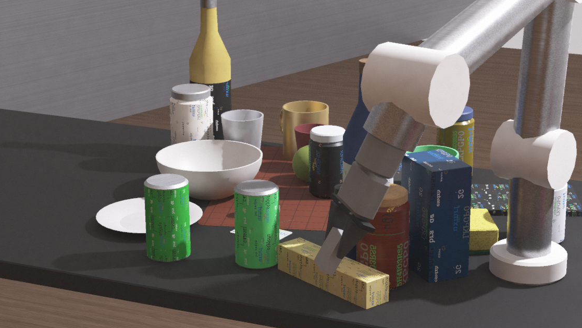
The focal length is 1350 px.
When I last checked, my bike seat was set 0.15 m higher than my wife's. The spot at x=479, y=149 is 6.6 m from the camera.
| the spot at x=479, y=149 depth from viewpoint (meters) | 6.6 |
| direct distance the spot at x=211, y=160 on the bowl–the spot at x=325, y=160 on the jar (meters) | 0.3 |
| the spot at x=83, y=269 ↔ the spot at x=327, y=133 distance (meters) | 0.64 |
